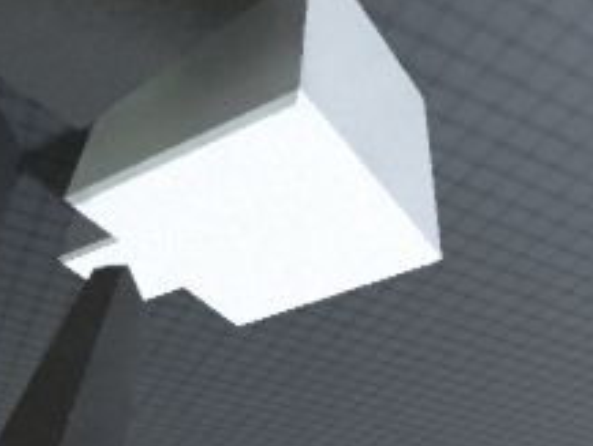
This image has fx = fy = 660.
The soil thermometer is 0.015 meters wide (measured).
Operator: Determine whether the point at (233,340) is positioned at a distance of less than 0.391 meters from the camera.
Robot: yes
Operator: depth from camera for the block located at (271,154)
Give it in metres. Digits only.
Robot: 0.105
